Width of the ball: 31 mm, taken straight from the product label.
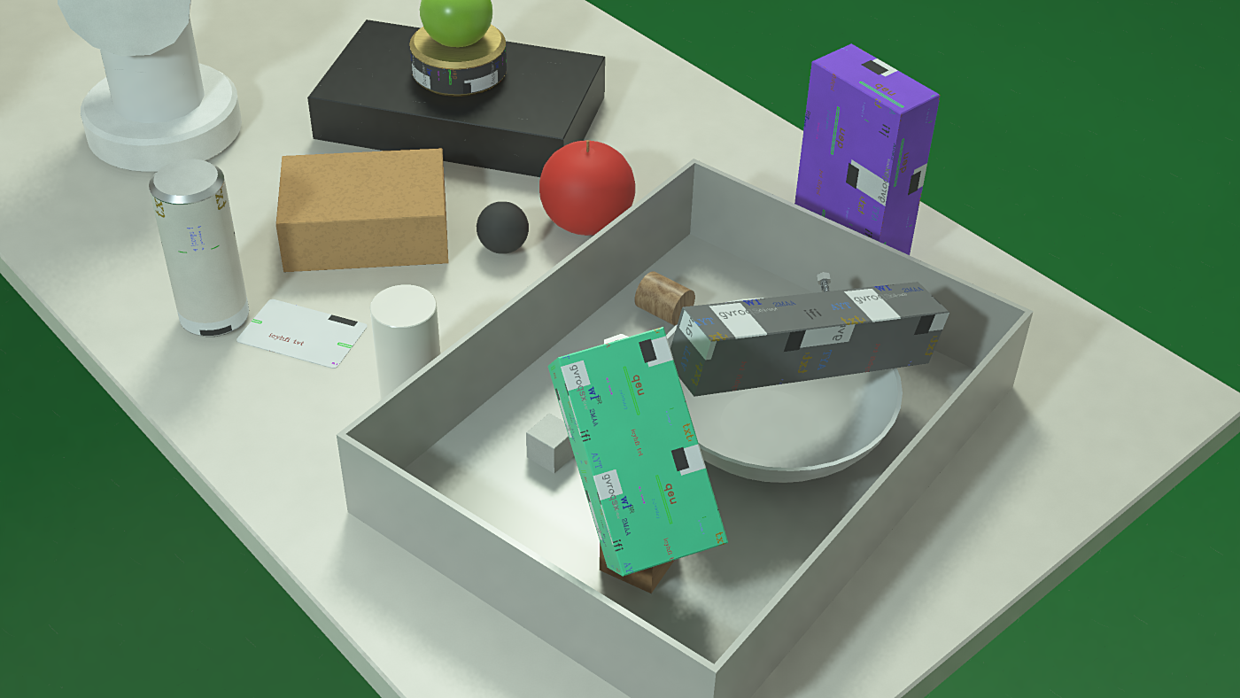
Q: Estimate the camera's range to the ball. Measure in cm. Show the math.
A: True span = 3.1 cm, as given
Endpoints: (476, 227), (528, 227)
Span in pixels = 528 - 476 = 52 px
Focal length ≈ 1520 px
Depth = focal length * true span / span in pixels = 1520 * 3.1 / 52 = 90.6 cm
